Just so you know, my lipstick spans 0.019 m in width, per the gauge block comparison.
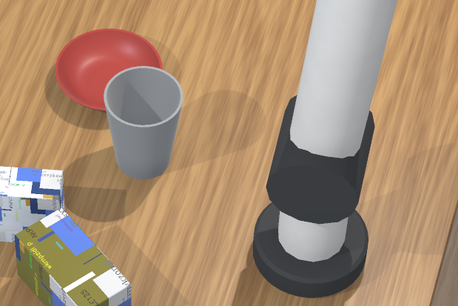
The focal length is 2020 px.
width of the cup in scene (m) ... 0.08
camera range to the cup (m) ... 2.28
